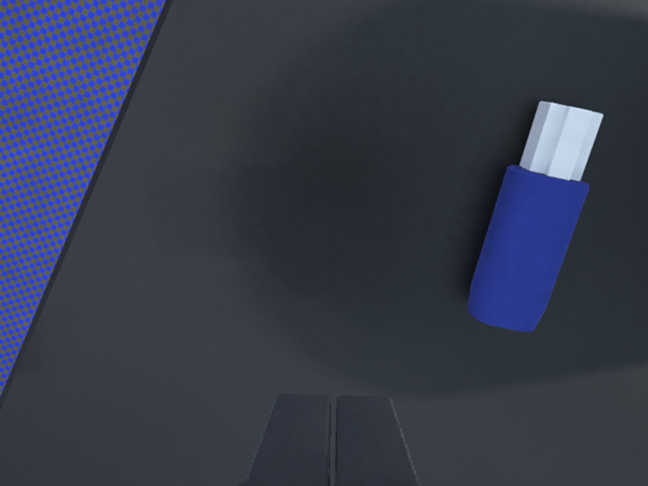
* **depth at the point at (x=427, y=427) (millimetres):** 151
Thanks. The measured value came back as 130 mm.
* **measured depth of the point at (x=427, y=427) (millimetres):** 130
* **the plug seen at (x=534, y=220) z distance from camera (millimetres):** 103
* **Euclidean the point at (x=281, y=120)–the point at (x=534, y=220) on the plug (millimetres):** 52
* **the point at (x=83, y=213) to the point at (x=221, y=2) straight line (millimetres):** 52
